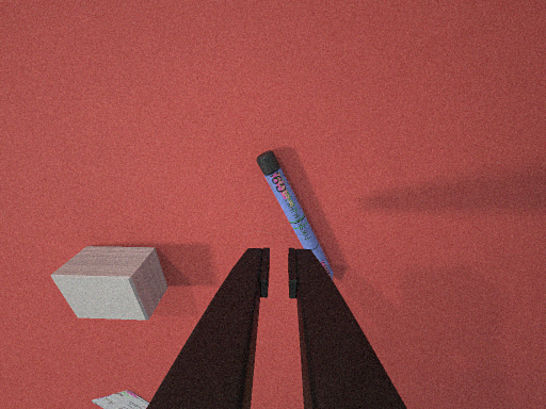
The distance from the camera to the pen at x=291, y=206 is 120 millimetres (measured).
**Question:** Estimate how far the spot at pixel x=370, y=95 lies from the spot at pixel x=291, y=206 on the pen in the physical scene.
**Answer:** I get 65 millimetres.

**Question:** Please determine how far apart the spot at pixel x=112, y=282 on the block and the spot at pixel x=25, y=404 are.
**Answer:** Straight line: 339 millimetres.

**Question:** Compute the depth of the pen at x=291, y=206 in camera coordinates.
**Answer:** The depth is 120 millimetres.

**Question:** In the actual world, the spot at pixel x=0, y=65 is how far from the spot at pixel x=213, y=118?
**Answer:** It comes to 101 millimetres.

